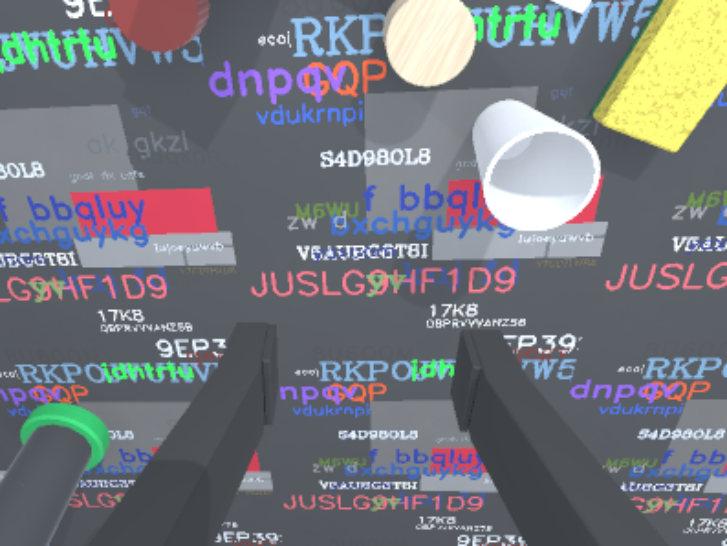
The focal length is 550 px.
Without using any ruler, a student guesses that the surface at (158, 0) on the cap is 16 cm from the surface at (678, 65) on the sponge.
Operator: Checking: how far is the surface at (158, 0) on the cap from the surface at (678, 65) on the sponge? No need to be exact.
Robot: 34 cm
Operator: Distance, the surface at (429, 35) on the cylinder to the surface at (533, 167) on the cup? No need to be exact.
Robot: 13 cm
